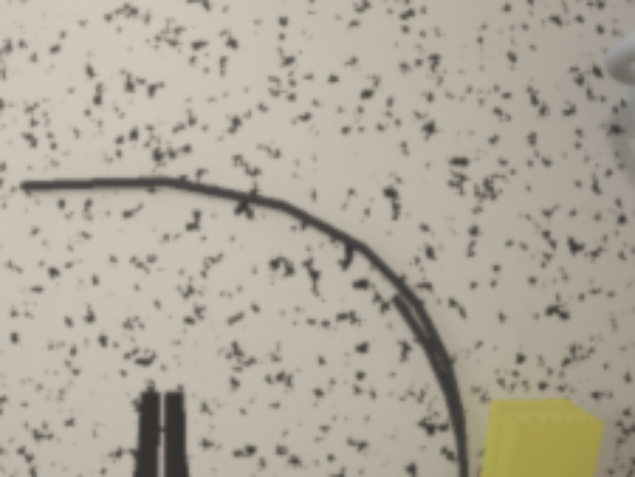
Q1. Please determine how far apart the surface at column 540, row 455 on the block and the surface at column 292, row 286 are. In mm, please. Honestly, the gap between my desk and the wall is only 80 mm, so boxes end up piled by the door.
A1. 123

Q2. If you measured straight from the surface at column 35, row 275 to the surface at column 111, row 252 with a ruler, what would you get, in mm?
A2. 37

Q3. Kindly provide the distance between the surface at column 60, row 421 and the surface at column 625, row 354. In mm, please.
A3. 261

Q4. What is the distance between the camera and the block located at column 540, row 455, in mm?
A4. 225

